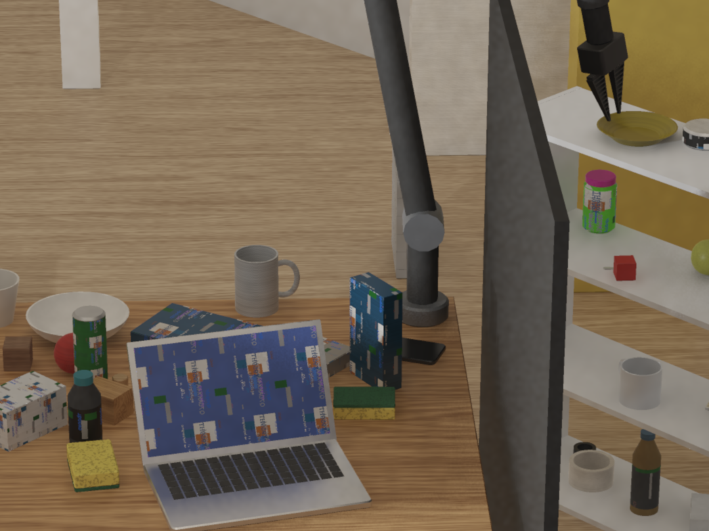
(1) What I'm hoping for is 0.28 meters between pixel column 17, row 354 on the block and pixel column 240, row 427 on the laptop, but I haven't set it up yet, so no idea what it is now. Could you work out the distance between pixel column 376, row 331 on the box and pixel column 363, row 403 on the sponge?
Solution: ~0.13 meters
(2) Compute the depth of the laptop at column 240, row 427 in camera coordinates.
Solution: ~4.36 meters
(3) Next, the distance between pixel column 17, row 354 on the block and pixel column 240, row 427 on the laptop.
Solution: ~0.46 meters
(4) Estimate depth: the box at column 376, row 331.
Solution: ~4.52 meters
